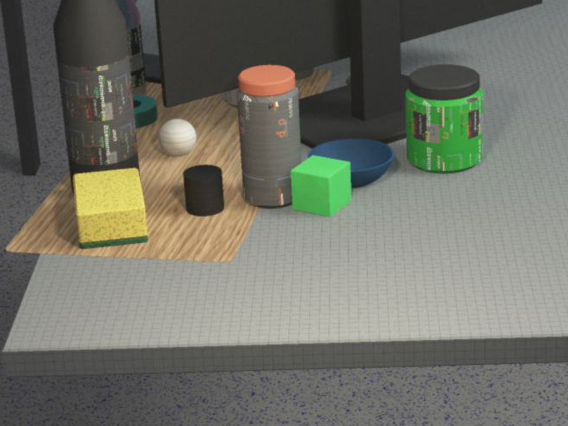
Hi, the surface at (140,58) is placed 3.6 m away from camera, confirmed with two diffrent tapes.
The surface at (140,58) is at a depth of 3.6 m.
